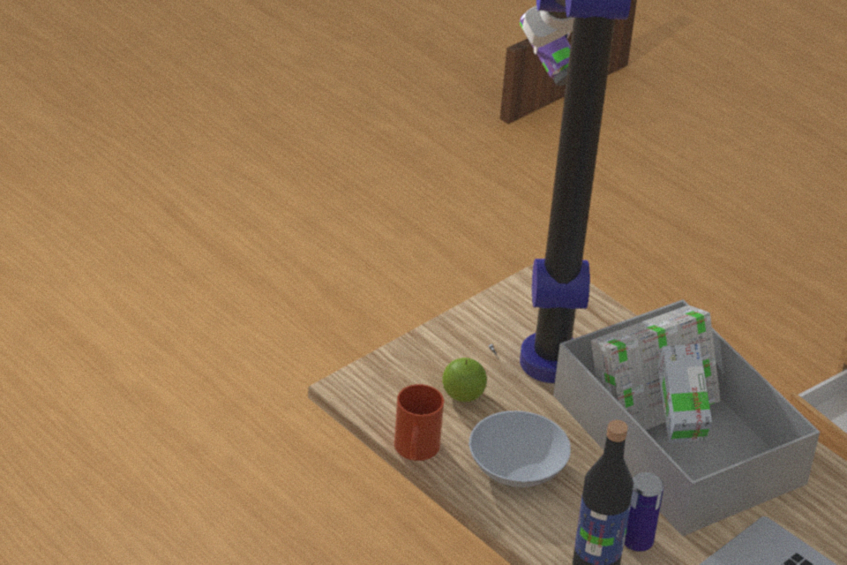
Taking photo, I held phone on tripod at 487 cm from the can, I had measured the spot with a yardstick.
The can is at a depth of 487 cm.
